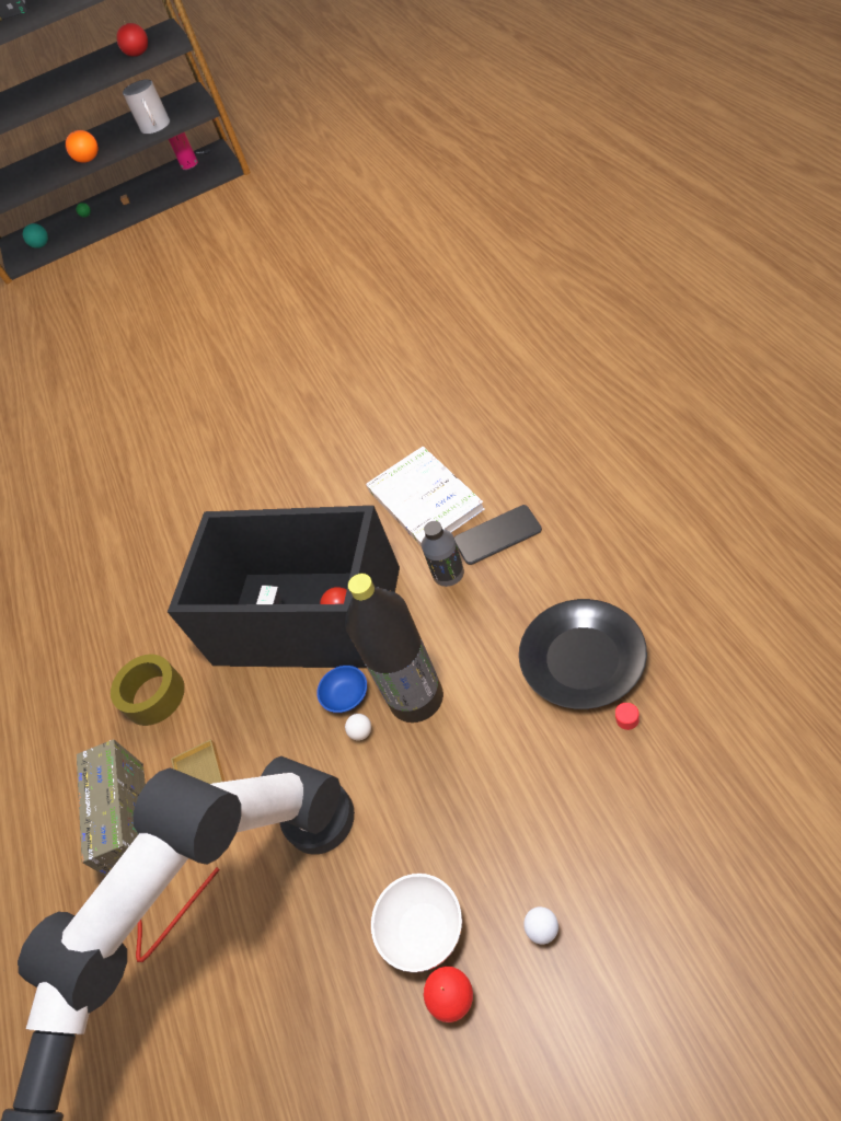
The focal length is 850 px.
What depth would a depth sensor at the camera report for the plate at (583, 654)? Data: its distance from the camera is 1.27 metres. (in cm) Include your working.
Distance from the camera ≈ 127.0 cm, as given
So the depth is 127.0 cm.
